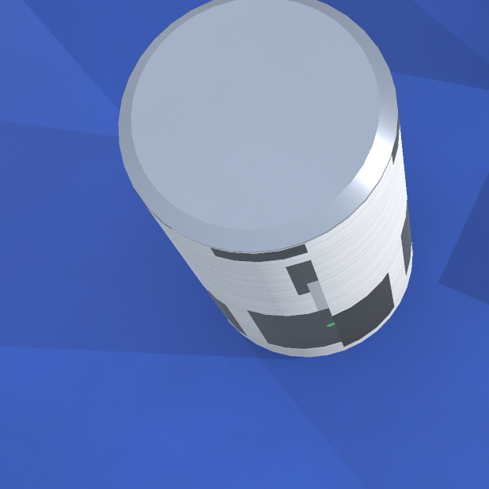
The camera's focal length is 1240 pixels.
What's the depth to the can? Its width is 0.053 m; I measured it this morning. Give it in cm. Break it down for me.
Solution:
Real size = 5.3 cm (as stated)
Edge pixels: (176, 247), (395, 90)
Apparent size = sqrt((395 - 176)**2 + (247 - 90)**2) = 269 px
Depth = focal length * real size / apparent size = 1240 * 5.3 / 269 = 24.4 cm
